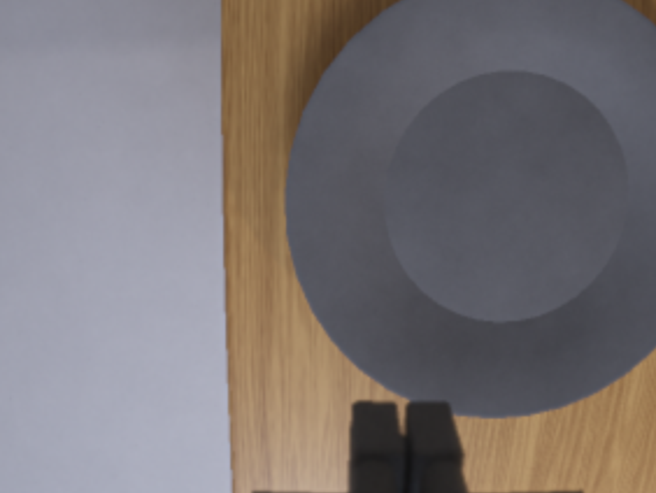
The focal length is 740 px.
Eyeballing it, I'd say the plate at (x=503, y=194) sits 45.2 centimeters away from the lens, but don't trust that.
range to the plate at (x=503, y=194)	36.4 centimeters
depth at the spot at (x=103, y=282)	106.8 centimeters
